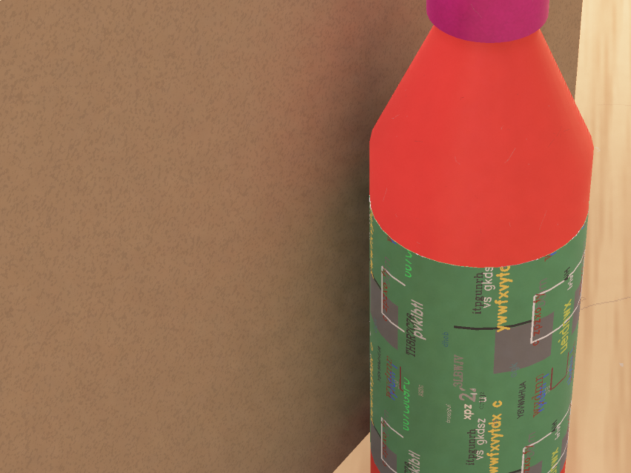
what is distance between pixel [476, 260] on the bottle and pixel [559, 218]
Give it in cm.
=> Around 2.4 centimetres, point to point.
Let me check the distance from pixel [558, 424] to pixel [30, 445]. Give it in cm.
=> About 16.8 centimetres.
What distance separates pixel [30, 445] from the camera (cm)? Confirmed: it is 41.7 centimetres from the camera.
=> The stated value is 41.7 centimetres.
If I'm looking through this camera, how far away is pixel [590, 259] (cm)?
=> The camera is 63.9 centimetres from pixel [590, 259].
